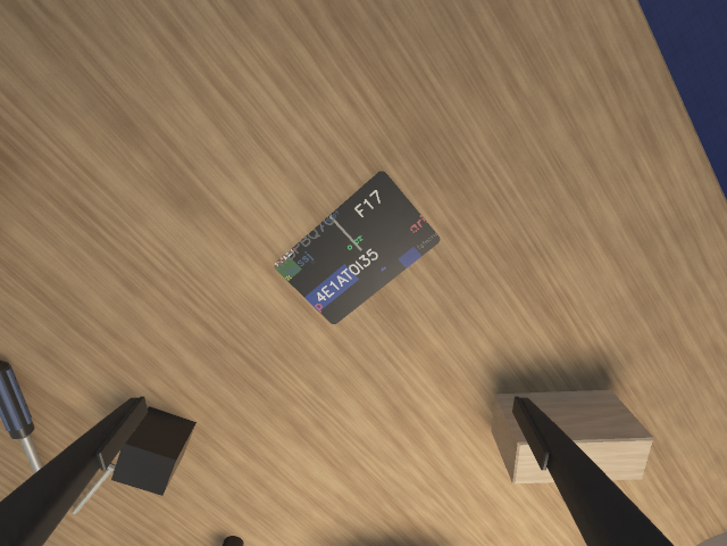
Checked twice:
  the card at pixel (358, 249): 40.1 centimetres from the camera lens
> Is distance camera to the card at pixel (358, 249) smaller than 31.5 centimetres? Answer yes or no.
No.
